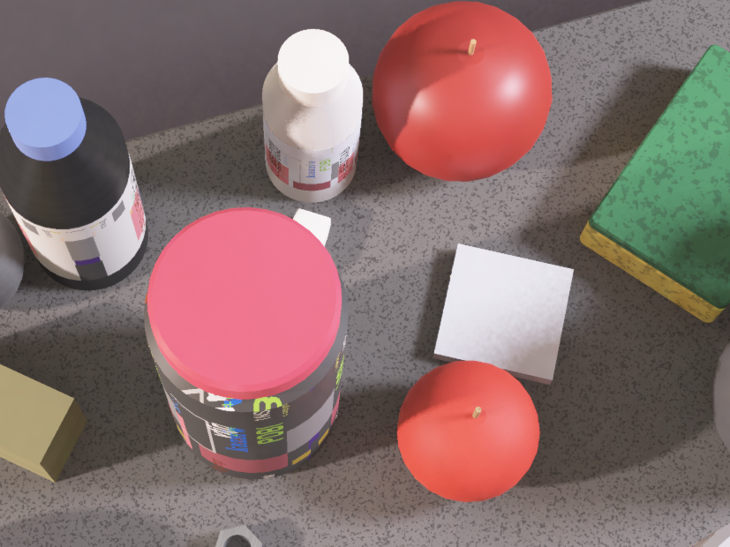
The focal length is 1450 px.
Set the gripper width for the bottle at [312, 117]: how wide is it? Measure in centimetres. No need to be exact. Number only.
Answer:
4
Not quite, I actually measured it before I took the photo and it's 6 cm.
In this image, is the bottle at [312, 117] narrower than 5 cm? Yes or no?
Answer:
no
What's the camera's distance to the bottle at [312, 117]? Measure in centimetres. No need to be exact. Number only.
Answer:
87
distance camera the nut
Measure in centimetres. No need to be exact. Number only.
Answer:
89
